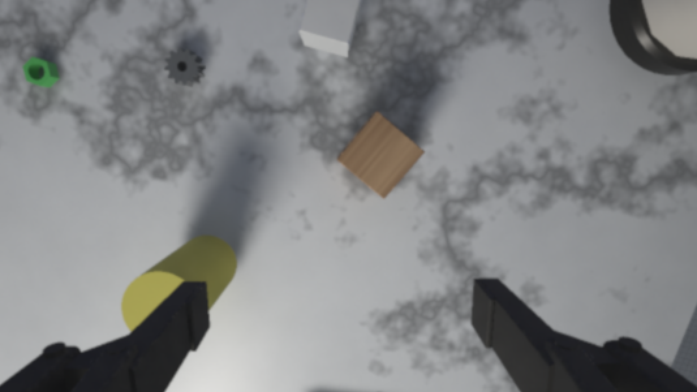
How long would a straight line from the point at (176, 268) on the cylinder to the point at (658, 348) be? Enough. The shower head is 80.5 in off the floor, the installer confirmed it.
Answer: About 13 in.
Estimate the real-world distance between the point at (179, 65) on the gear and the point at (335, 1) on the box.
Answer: About 4.2 in.
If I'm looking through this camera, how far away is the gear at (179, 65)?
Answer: About 9.6 in.
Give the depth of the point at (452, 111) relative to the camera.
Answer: About 10.2 in.
